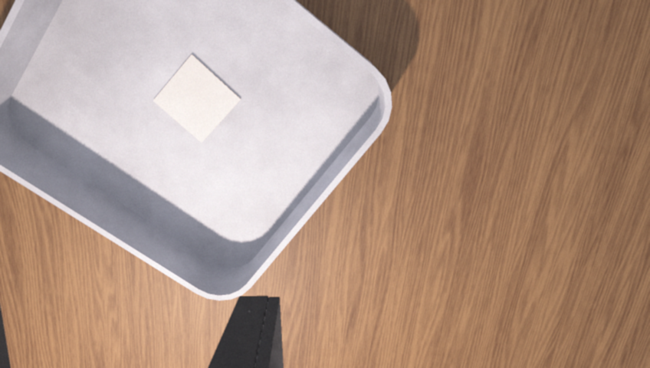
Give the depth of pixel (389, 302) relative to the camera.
Pixel (389, 302) sits about 43.3 centimetres away.
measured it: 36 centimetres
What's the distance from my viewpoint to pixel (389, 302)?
That's given as 36 centimetres.
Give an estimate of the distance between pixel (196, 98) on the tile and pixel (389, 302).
I get 21.1 centimetres.
